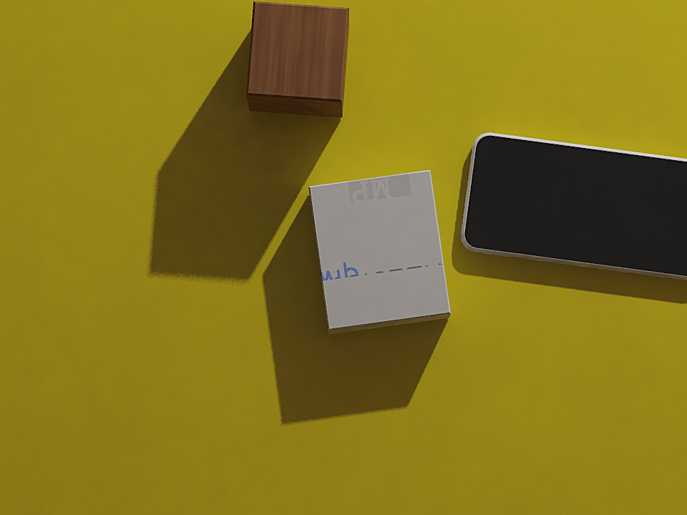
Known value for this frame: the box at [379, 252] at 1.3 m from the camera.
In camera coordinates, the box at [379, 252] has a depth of 1.3 m.
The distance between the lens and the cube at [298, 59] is 1.29 m.
